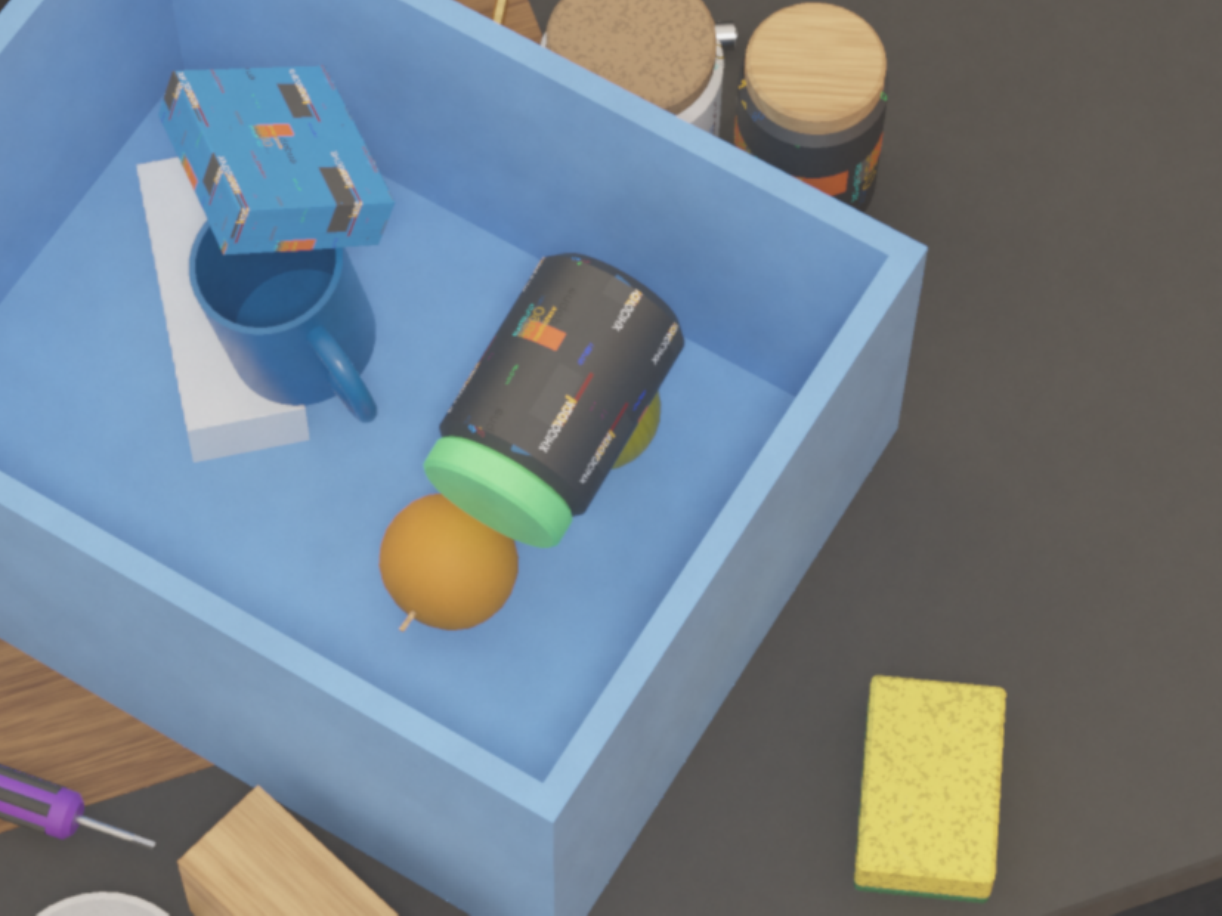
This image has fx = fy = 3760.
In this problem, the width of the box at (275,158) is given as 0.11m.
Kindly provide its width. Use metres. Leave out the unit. 0.11
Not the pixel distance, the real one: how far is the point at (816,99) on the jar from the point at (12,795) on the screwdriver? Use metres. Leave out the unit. 0.64
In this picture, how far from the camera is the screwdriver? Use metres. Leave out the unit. 2.22
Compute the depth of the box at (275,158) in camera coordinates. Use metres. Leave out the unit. 2.2
